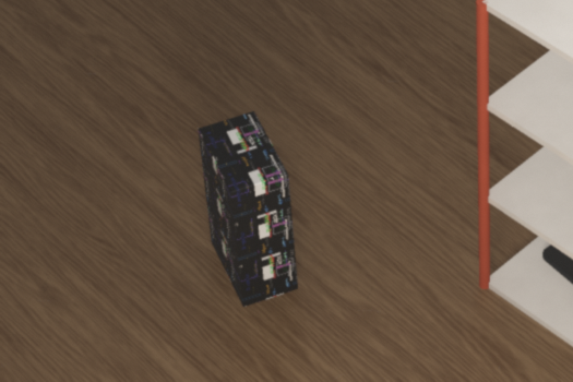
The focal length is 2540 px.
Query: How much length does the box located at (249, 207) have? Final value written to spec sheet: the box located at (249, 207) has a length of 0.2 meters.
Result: 0.2 meters.
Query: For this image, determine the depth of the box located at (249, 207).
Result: 2.6 meters.
